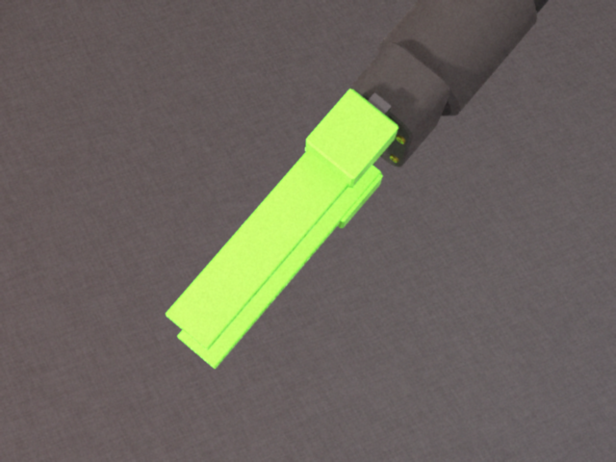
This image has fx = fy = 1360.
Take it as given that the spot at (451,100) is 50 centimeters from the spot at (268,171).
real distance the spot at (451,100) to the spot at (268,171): 50 centimeters
